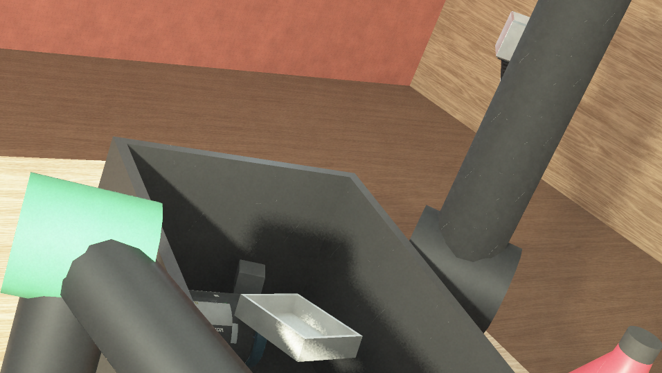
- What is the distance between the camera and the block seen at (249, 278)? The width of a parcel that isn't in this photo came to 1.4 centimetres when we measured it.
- approx. 104.6 centimetres
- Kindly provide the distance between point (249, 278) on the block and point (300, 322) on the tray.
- approx. 7.7 centimetres
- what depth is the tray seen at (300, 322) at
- approx. 103 centimetres
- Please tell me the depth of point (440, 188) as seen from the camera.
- approx. 353.2 centimetres
